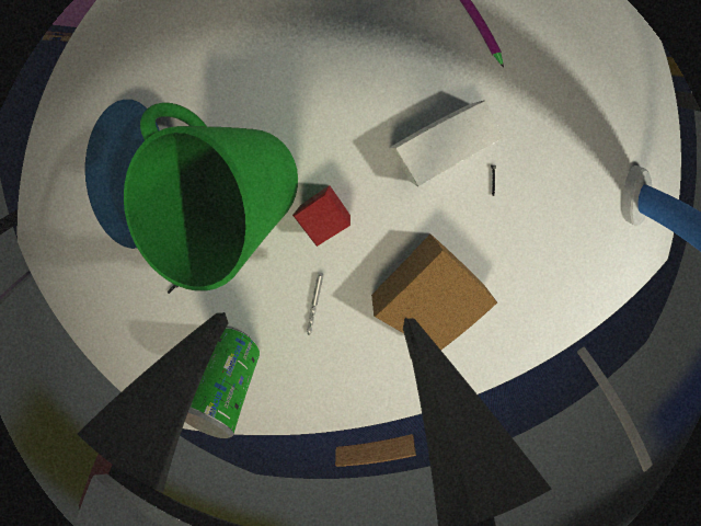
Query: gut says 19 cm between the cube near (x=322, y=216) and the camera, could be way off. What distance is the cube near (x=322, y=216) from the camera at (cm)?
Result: 16.4
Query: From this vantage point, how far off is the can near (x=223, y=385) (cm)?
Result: 19.2
